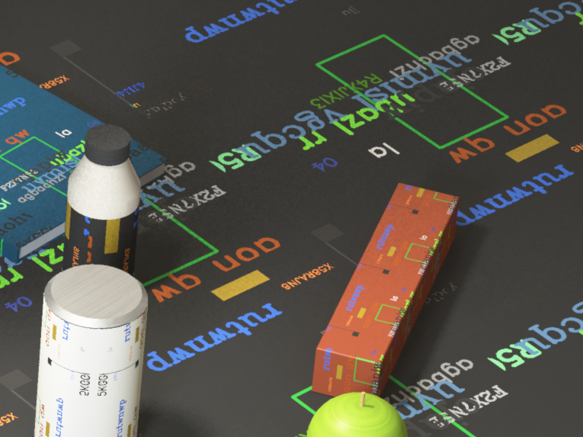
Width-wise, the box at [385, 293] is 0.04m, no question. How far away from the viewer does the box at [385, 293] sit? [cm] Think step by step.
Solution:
Physical span: about 4.0 cm (your figure)
Endpoints: (351, 278), (419, 310)
Span in the image = sqrt((419 - 351)^2 + (310 - 278)^2) = 75 px
Focal length: about 4450 px
Distance from the camera = focal length * physical span / span in the image = 4450 * 4.0 / 75 = 237.3 cm
